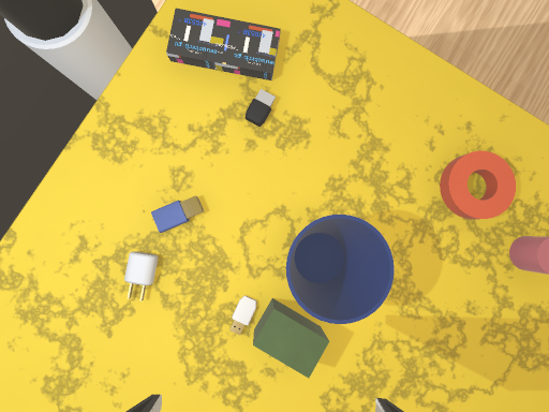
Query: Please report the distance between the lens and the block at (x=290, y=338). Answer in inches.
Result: 12.8 in.
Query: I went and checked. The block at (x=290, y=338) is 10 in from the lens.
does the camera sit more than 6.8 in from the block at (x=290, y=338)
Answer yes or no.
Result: Yes.
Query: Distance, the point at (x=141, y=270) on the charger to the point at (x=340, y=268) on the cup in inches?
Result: 6.2 in.
